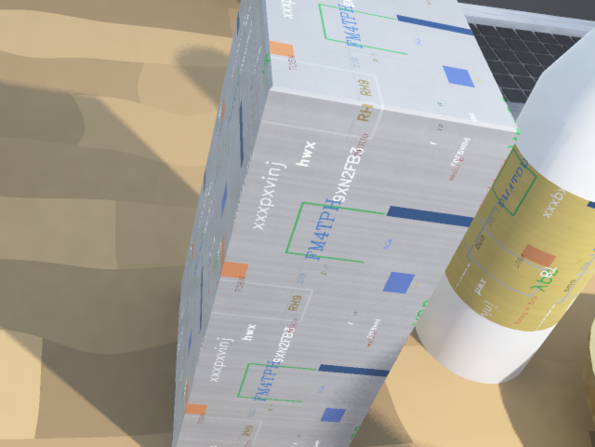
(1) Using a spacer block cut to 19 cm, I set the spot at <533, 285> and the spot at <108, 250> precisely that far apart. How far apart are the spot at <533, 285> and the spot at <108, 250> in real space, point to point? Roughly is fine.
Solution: 19 cm
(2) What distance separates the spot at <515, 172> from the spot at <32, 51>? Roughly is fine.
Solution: about 30 cm
